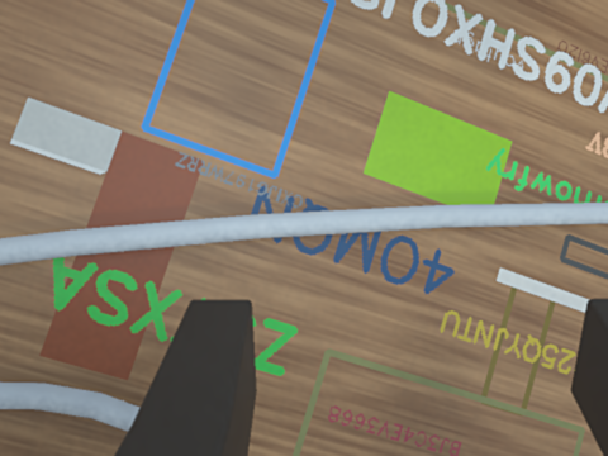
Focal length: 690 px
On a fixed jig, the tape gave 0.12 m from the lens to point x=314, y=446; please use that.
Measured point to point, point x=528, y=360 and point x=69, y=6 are 0.103 m apart.
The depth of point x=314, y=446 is 0.12 m.
